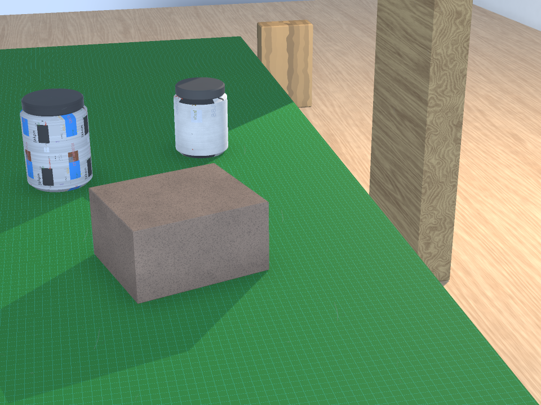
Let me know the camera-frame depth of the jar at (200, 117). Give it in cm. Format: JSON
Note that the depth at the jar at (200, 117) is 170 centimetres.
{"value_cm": 170}
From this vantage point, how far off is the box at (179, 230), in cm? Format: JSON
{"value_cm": 124.1}
